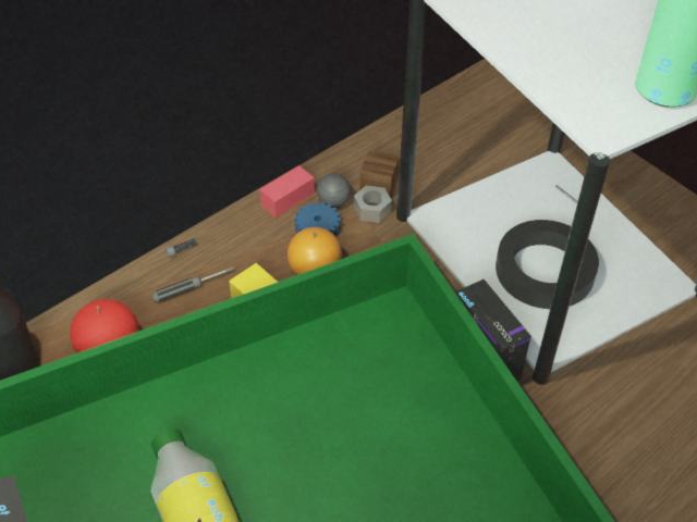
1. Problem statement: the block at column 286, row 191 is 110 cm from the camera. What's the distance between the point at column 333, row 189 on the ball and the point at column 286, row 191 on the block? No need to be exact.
roughly 5 cm
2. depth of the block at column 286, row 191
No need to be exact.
110 cm
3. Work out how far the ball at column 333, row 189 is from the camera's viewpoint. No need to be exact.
roughly 109 cm
